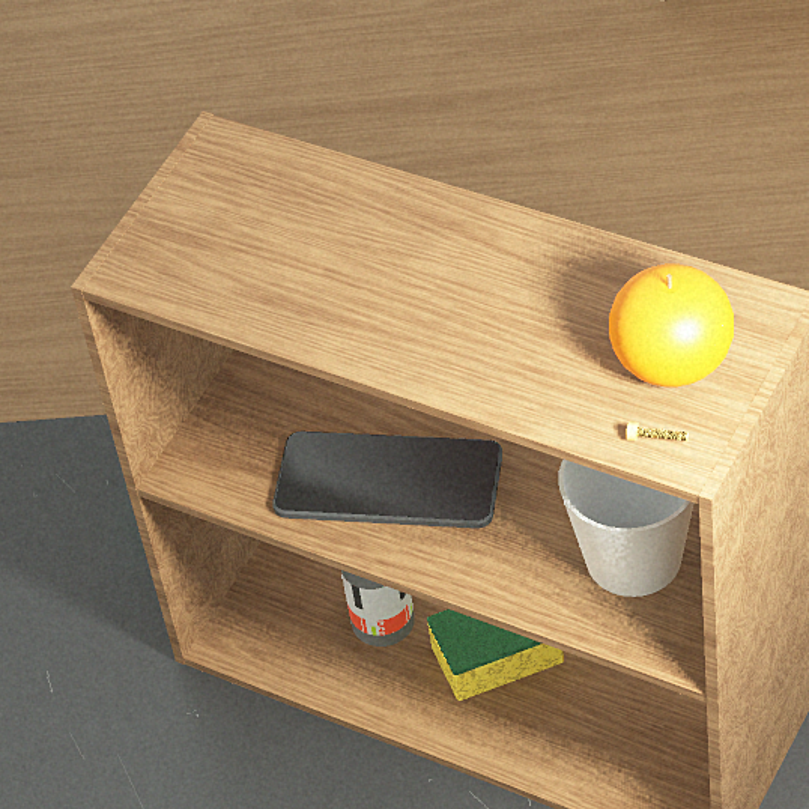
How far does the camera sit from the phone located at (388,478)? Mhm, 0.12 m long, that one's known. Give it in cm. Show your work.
Real span = 12.0 cm (given)
Opposite edges: (278, 474), (496, 484)
Span in the image = sqrt((496 - 278)**2 + (484 - 474)**2) = 218 px
Focal length ~ 2900 px
Distance from the camera = focal length * real span / span in the image = 2900 * 12.0 / 218 = 159.6 cm
